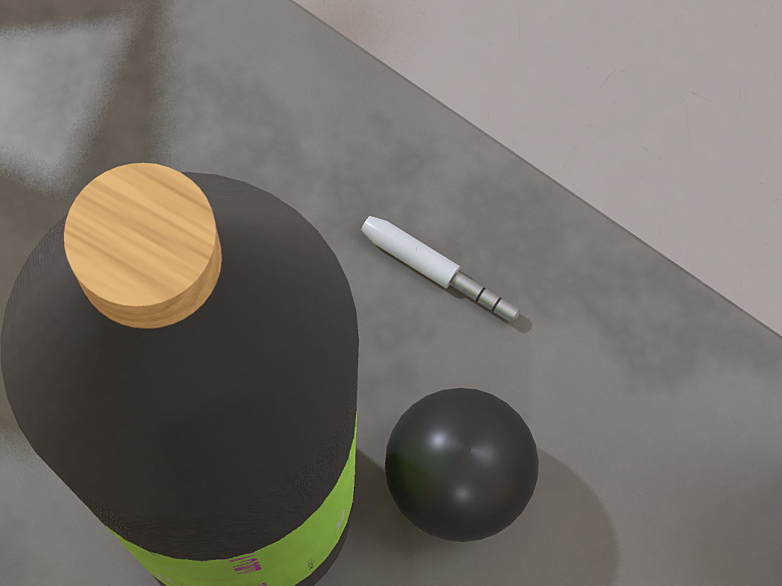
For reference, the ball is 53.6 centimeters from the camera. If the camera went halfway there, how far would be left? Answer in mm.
268 millimeters

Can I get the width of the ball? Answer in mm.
53 millimeters

